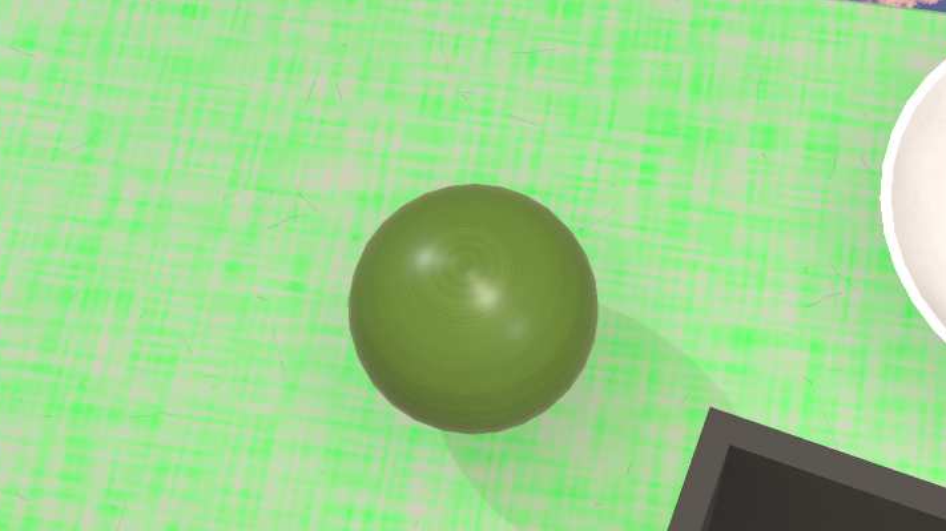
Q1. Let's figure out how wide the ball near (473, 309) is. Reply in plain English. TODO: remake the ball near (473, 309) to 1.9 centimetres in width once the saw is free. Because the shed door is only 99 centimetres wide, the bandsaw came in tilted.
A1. In reality, the ball near (473, 309) is 7.1 centimetres wide.

